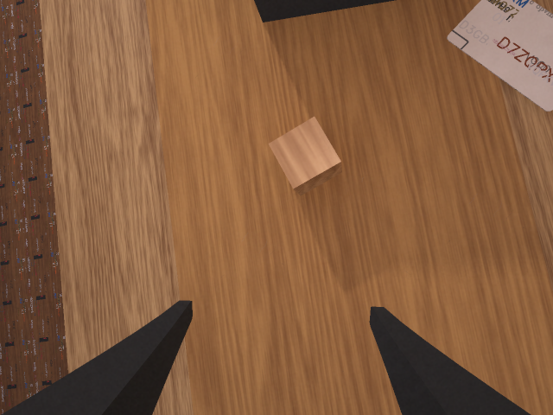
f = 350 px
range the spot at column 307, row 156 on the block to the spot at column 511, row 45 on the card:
0.163 m
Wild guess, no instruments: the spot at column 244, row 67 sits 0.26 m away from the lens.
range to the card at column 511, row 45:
0.241 m
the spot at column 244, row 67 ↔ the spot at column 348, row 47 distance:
0.082 m
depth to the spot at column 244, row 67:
0.28 m
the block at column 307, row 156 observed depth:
0.227 m
